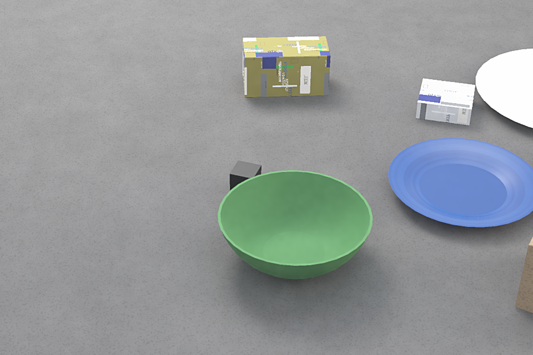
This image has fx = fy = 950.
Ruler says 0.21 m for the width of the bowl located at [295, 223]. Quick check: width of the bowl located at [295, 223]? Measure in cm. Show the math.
Physical span = 21.0 cm (your figure)
Answer: 21.0 cm
